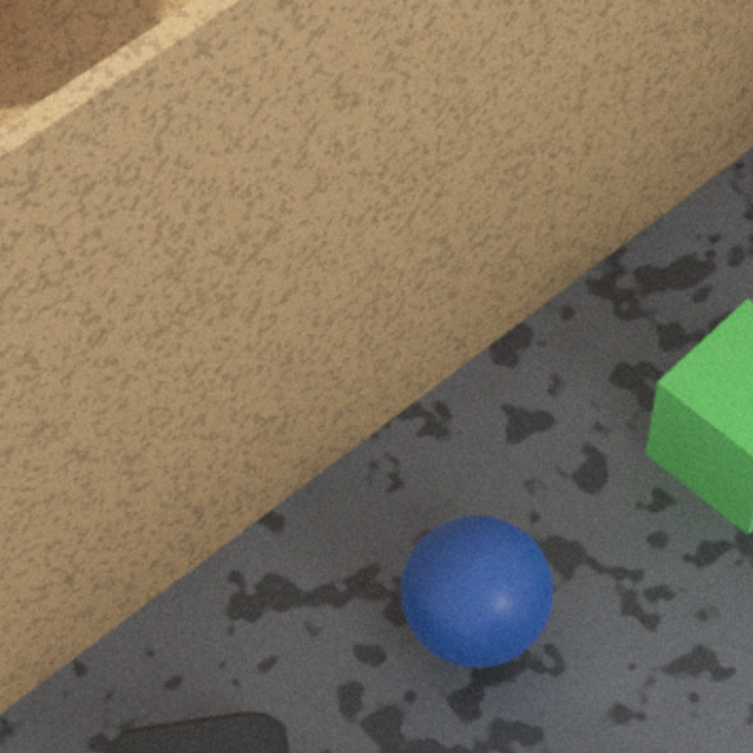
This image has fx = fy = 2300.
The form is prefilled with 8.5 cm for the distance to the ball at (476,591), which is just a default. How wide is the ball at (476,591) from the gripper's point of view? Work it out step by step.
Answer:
Distance from the camera ≈ 49.8 cm
Opposite edges: (402, 592), (551, 592)
Size in pixels = 551 − 402 = 149 px
Actual size = distance from the camera × size in pixels / focal length = 49.8 × 149 / 2300 = 3.2 cm
